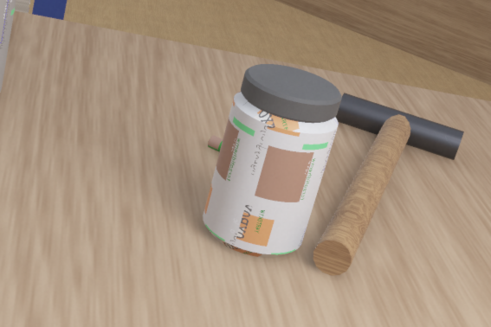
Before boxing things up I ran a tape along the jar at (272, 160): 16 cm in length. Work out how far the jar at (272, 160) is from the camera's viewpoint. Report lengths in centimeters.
About 82.7 cm
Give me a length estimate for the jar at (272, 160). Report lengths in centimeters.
16 cm
